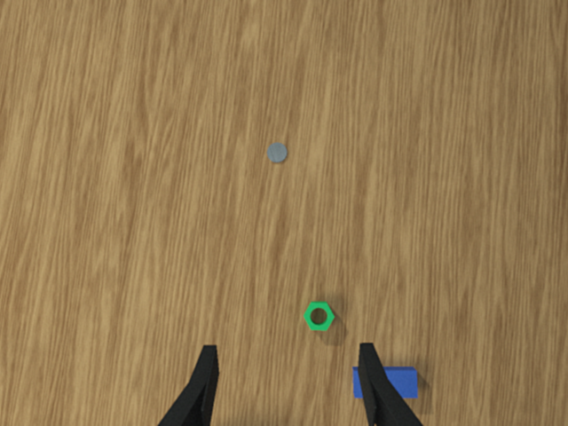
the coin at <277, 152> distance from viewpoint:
45 cm
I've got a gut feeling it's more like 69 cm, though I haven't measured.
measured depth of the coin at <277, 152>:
45 cm
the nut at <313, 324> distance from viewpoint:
42 cm
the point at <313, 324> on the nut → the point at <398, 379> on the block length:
9 cm
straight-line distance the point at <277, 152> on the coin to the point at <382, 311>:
19 cm
